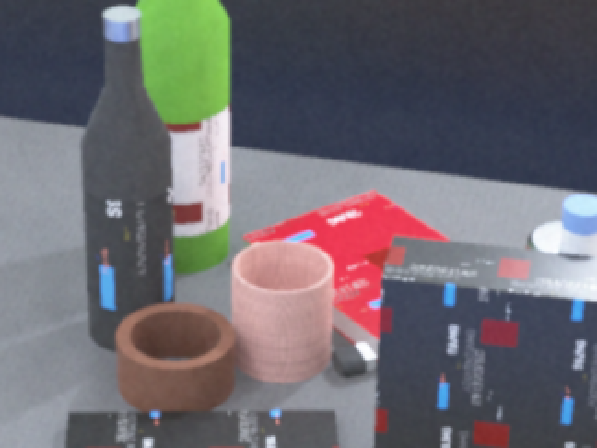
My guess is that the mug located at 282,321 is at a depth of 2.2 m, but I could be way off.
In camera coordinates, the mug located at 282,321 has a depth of 1.63 m.
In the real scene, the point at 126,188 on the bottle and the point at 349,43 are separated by 0.55 m, point to point.
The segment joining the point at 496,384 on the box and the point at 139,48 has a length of 0.4 m.
